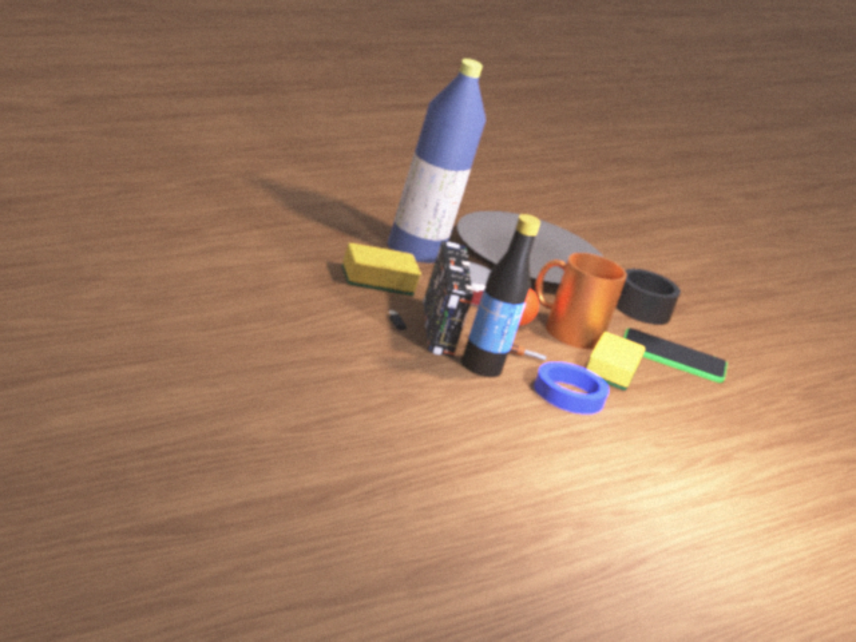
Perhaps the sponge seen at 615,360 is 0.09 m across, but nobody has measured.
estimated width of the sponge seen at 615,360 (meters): 0.07
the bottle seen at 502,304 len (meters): 0.24
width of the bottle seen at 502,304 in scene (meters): 0.06
